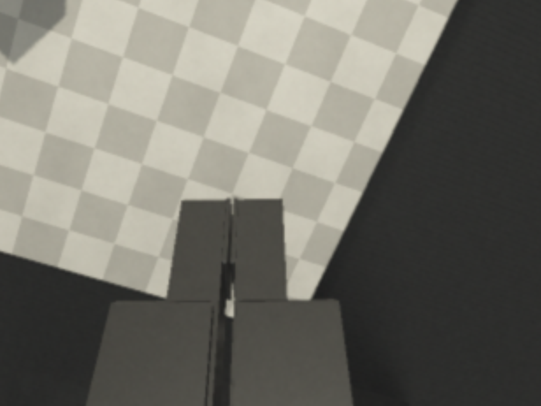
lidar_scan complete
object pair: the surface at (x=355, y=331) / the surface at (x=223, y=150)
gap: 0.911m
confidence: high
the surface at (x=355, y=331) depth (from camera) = 1.123m
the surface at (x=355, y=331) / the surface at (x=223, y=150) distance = 0.911m
